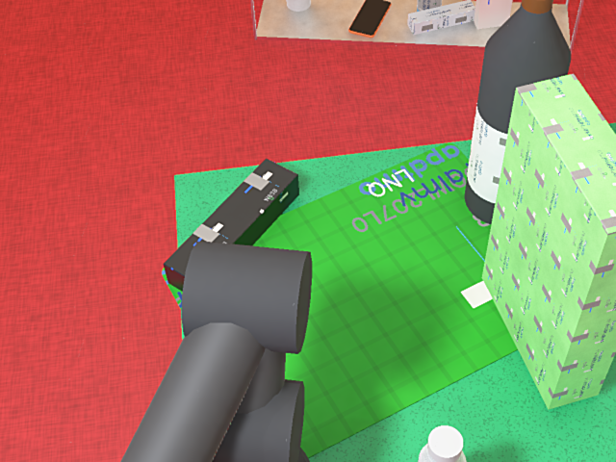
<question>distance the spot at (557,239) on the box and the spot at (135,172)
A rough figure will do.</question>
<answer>163 cm</answer>
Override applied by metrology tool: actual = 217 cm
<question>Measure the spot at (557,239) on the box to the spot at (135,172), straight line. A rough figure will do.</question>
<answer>217 cm</answer>
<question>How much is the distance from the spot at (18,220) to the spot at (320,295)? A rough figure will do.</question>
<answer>182 cm</answer>
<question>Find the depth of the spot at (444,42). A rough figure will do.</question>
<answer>343 cm</answer>
